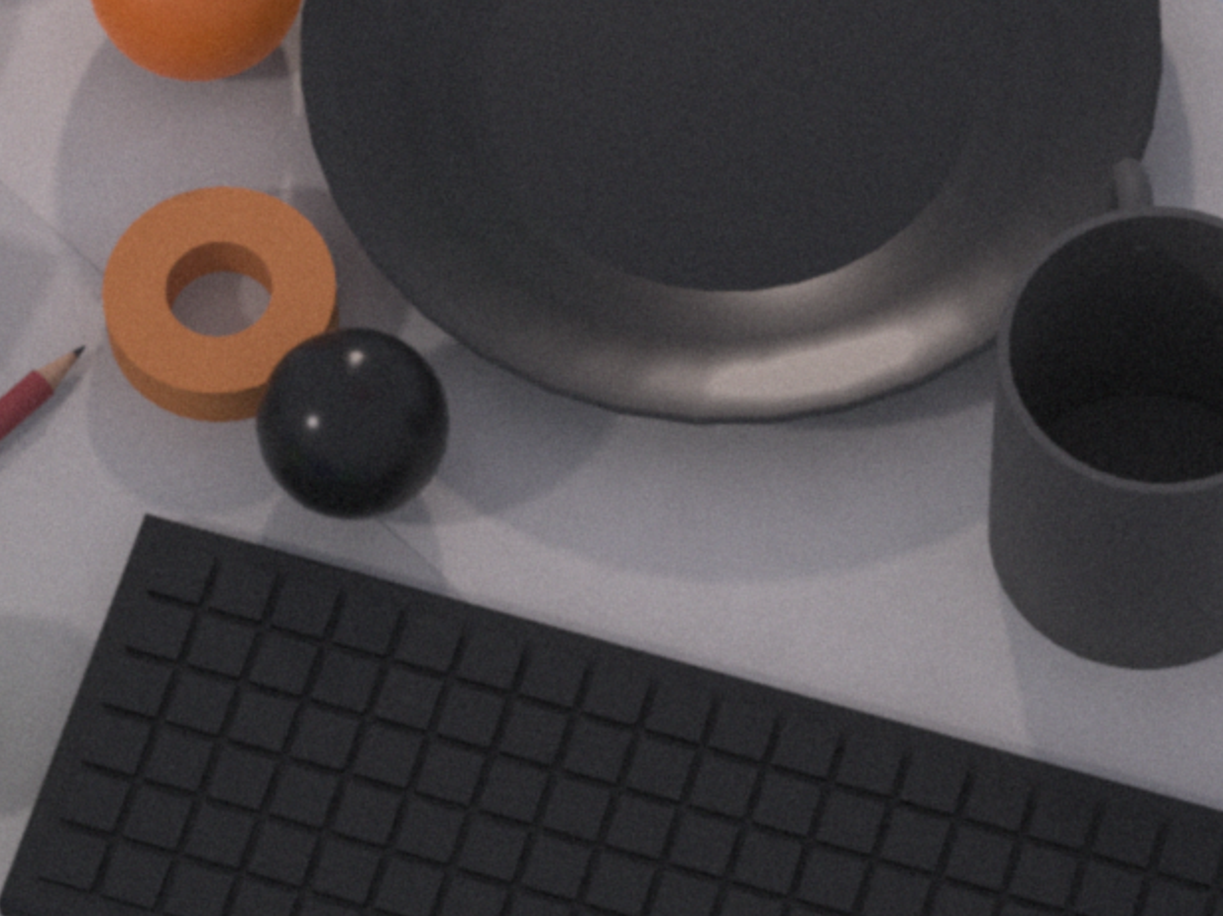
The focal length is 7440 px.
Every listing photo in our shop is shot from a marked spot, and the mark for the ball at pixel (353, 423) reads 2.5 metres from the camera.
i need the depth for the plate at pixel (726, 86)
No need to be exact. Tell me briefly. 2.6 metres.
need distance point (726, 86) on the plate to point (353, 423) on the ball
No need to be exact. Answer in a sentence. I get 0.2 metres.
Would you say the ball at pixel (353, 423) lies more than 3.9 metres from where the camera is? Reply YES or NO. NO.
